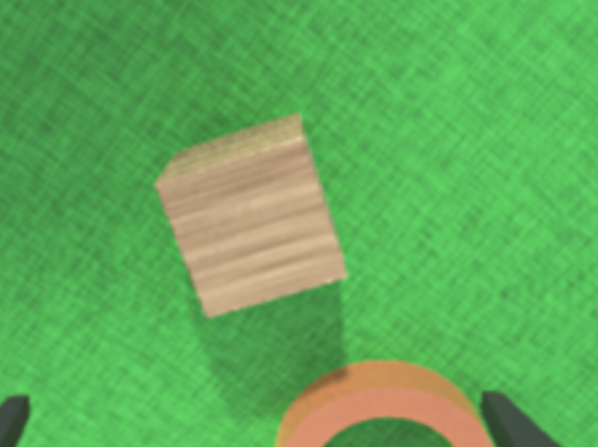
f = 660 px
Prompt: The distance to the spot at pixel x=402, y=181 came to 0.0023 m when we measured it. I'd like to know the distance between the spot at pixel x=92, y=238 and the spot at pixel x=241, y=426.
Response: Approx. 0.124 m.

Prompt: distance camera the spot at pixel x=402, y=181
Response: That 0.0023 m doesn't fit this picture. I'd estimate 0.303 m.

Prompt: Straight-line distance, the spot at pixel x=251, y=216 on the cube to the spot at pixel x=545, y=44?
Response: Approx. 0.149 m.

